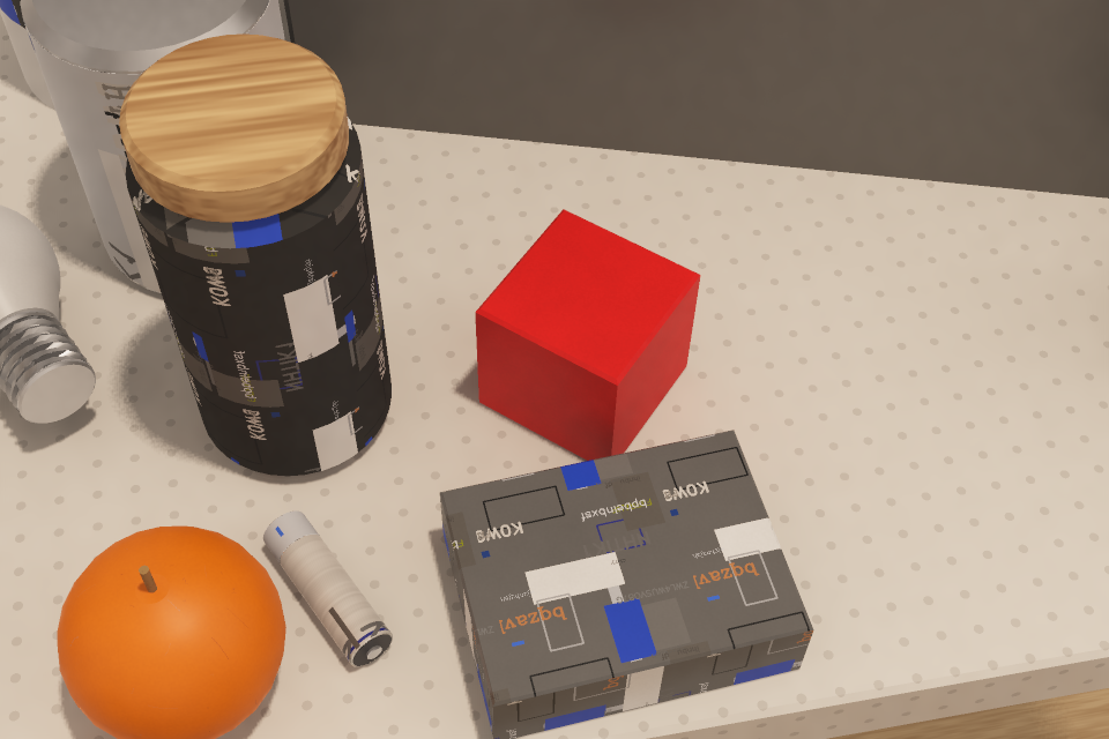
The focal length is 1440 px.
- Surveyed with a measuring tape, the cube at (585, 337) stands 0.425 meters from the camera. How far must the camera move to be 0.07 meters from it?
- 0.355 meters
